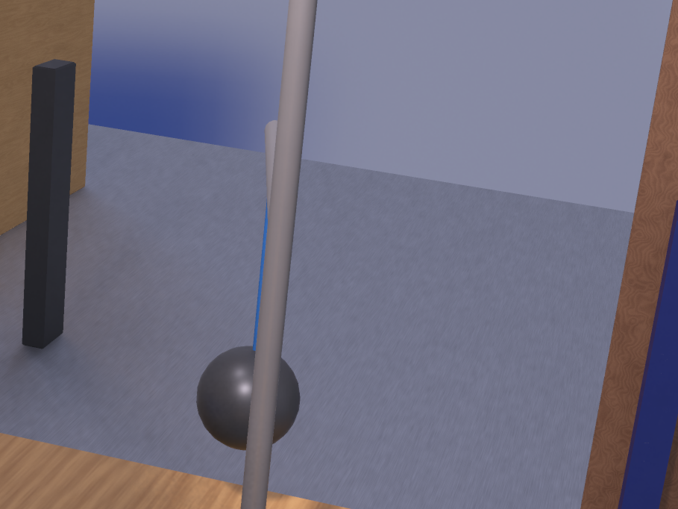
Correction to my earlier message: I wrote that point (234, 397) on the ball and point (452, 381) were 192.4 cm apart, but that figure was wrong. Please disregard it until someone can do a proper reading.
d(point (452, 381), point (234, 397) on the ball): 264.7 cm.
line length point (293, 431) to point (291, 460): 13.4 cm.
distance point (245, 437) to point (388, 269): 337.2 cm.
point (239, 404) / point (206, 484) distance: 11.9 cm.
